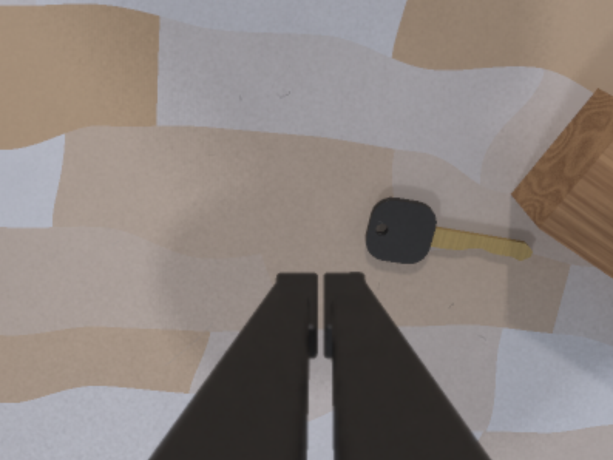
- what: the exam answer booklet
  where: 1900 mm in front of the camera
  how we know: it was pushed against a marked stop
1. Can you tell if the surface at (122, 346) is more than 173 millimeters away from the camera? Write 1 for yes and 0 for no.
1
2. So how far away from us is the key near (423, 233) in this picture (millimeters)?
About 221 millimeters
